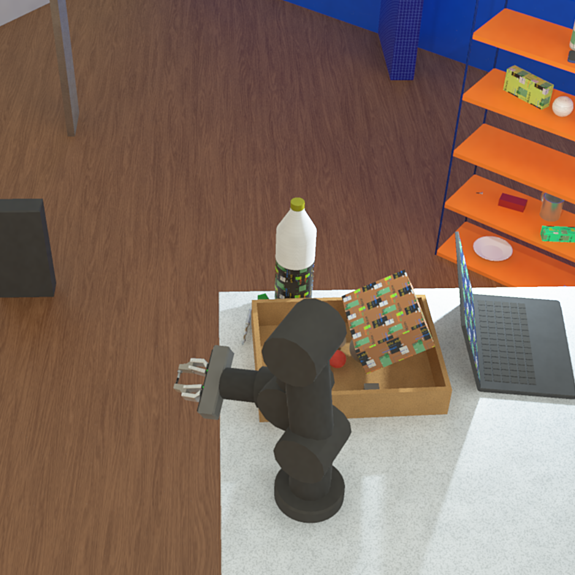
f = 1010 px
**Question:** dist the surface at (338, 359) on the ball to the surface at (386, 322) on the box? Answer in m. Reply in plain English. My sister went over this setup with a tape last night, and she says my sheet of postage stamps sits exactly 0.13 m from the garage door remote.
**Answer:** From the surface at (338, 359) on the ball to the surface at (386, 322) on the box it is 0.16 m.

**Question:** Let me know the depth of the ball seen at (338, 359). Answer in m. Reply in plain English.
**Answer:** In camera coordinates, the ball seen at (338, 359) has a depth of 2.2 m.

